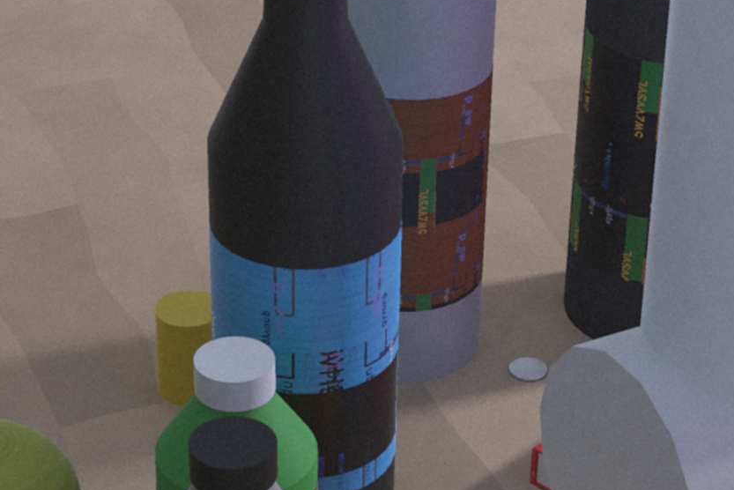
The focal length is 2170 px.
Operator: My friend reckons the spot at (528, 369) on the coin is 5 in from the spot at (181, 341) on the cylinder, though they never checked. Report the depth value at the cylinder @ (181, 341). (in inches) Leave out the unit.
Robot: 38.7
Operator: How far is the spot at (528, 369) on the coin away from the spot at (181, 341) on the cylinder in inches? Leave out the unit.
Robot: 6.6
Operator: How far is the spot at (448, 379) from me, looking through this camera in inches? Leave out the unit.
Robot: 40.4
